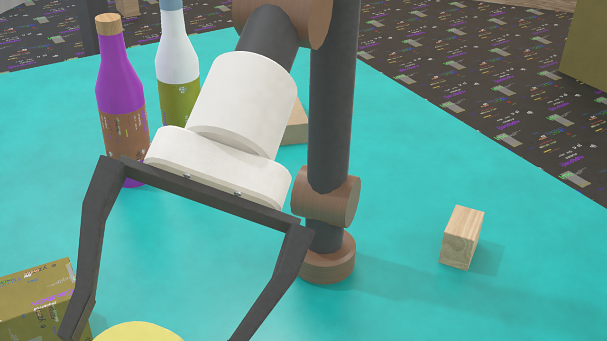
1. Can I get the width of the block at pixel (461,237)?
38 mm
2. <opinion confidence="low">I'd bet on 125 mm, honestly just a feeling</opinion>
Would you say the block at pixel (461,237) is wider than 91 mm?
No
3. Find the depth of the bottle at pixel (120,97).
783 mm
